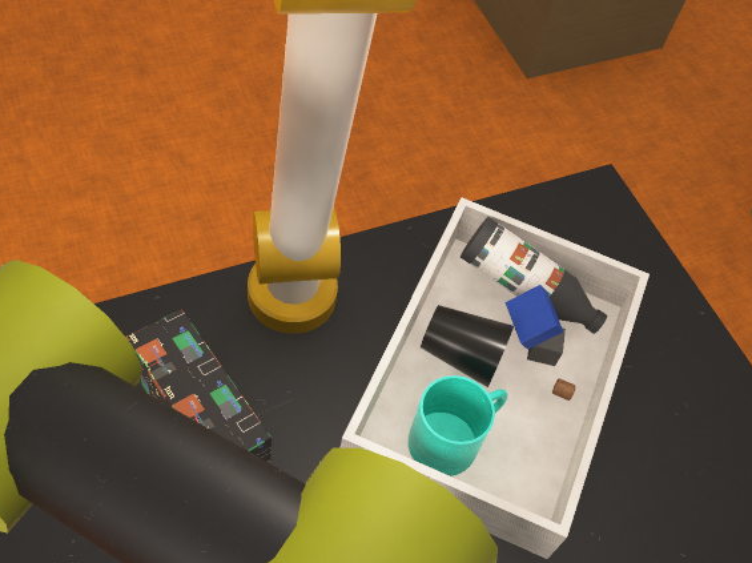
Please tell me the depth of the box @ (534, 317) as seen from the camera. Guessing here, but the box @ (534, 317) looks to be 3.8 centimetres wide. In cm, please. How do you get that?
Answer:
True span ≈ 5.1 cm
Endpoints: (514, 326), (552, 307)
Span in the image = √((552 - 514)² + (326 - 307)²) = 42 px
Focal length ≈ 910 px
Distance = focal length × true span / span in the image = 910 × 5.1 / 42 = 110.5 cm
